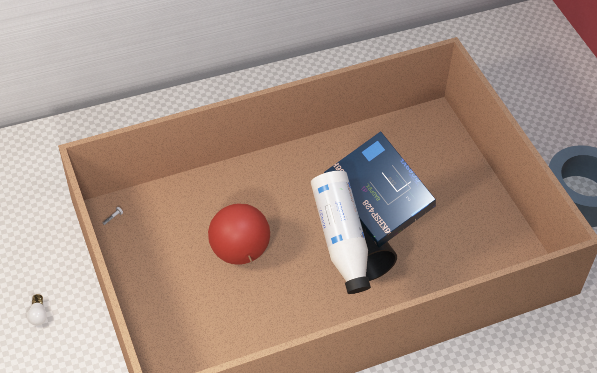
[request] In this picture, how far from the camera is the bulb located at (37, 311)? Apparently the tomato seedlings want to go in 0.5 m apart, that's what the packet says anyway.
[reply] 1.35 m
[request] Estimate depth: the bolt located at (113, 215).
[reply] 1.46 m
